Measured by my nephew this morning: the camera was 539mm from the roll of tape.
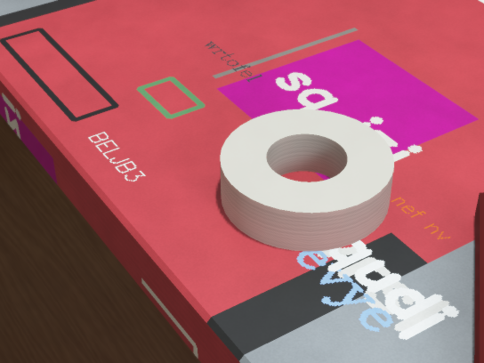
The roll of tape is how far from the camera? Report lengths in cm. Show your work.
Depth = 53.9 cm (your figure)
So the depth is 53.9 cm.
